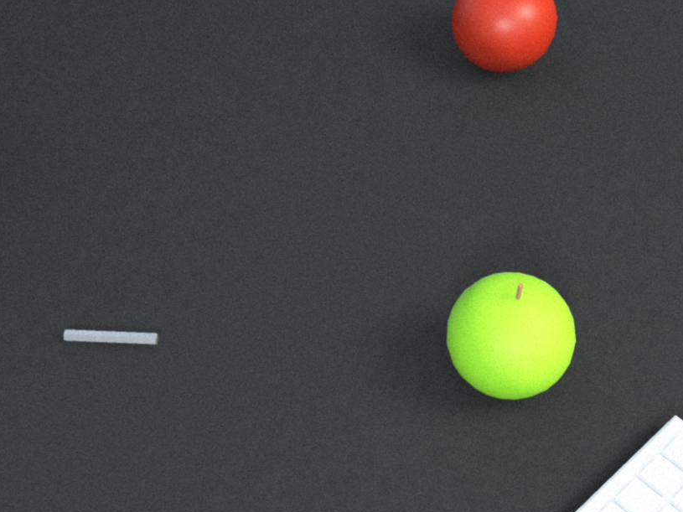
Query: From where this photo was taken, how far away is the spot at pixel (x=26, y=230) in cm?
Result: 64.1 centimeters
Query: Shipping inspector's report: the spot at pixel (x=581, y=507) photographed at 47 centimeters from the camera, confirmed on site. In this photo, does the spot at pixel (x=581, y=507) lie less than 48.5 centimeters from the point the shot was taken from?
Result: Yes
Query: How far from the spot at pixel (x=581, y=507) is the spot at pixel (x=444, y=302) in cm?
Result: 13.8 centimeters
